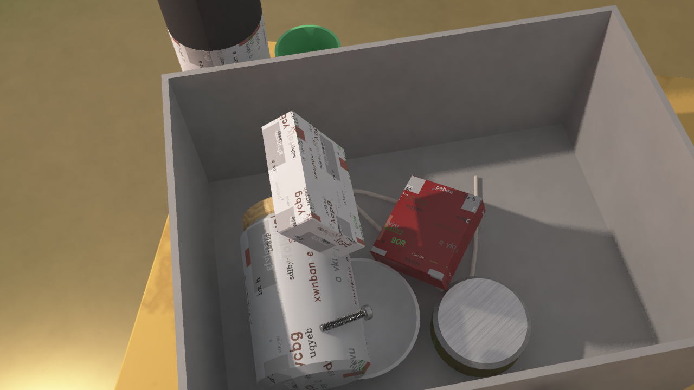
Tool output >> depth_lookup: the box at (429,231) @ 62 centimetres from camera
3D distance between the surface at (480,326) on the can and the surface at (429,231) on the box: 9.9 centimetres
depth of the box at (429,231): 62 centimetres
